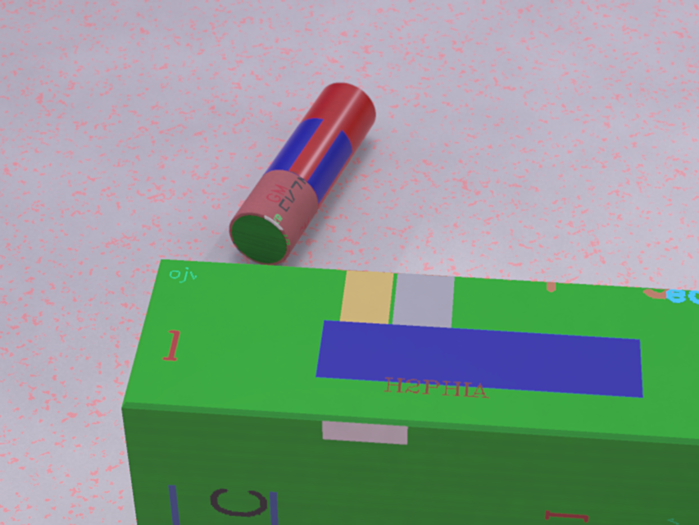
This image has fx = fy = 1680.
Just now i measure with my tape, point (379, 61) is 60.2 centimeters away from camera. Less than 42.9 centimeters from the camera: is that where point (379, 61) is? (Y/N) N
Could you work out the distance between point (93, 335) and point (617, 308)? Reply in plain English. It comes to 18.9 centimeters.
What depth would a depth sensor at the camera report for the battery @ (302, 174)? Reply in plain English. 52.2 centimeters.
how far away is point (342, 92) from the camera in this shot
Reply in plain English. It's 55.3 centimeters away.
